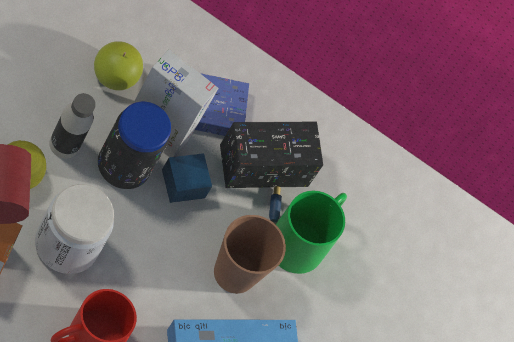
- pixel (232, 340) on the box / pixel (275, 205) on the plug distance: 0.23 m
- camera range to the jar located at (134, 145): 3.75 m
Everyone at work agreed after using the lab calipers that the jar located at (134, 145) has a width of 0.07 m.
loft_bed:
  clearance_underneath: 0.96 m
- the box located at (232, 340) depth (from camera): 3.56 m
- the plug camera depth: 3.68 m
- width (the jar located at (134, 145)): 0.07 m
